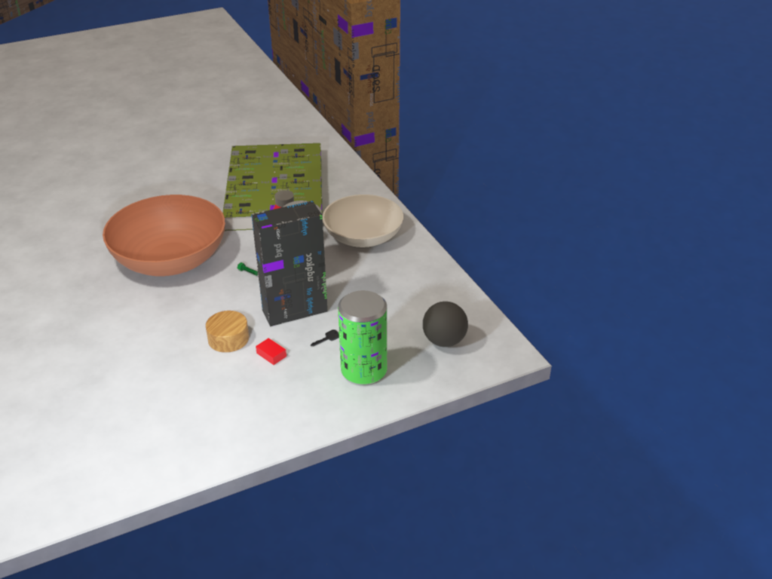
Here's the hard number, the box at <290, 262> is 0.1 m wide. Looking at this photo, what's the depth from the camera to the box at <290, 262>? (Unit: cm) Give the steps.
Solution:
True span = 10.0 cm (as stated)
Edges: (257, 267), (324, 259)
Span in the image = √((324 - 257)² + (267 - 259)²) = 67 px
Focal length ≈ 890 px
Distance from the camera = focal length × true span / span in the image = 890 × 10.0 / 67 = 132.8 cm
